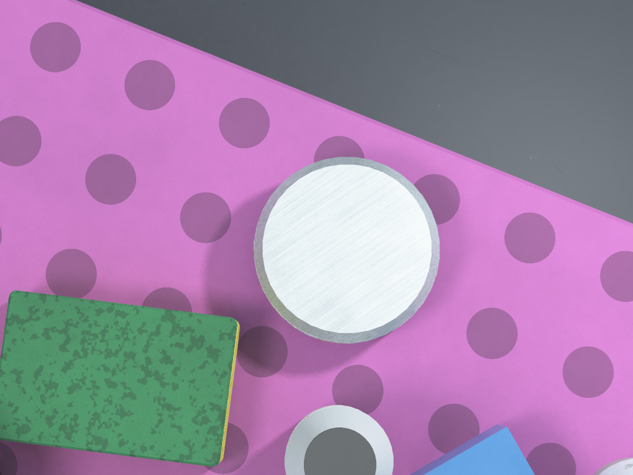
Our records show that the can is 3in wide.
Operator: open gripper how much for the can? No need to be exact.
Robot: 3in
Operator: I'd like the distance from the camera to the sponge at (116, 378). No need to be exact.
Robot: 31in
